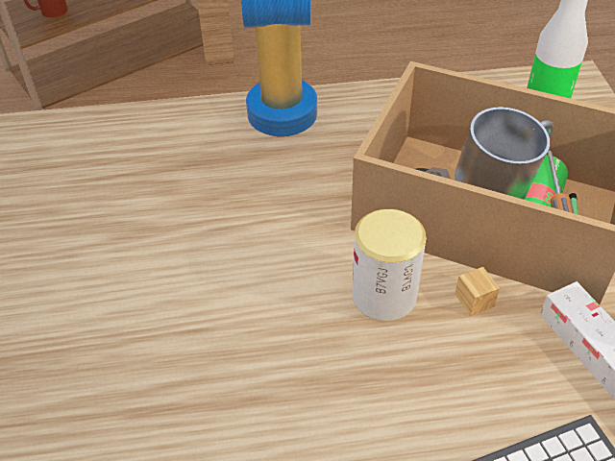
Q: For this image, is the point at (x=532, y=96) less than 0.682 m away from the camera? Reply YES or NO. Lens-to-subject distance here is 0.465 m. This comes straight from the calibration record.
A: YES
